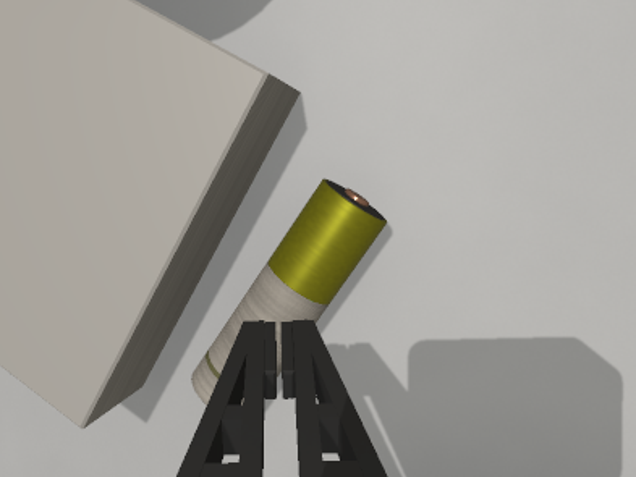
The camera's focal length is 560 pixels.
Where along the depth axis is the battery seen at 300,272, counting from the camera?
149 mm
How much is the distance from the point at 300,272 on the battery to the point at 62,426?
111 mm
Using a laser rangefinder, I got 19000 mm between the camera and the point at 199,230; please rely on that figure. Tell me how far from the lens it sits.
That 19000 mm doesn't fit this picture. I'd estimate 150 mm.
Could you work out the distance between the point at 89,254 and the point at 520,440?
127 mm
